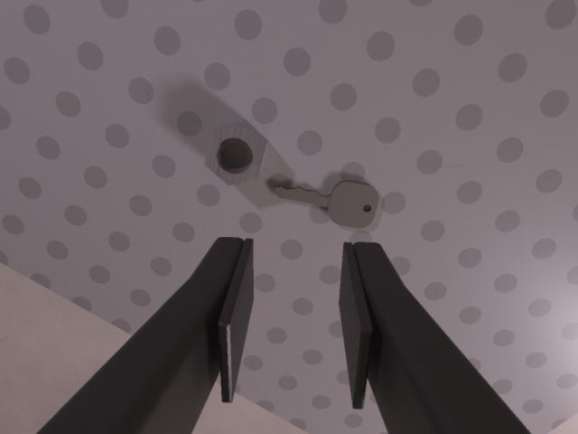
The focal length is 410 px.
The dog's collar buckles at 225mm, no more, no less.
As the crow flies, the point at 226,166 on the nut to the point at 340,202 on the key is 58mm.
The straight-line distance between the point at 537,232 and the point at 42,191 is 255mm.
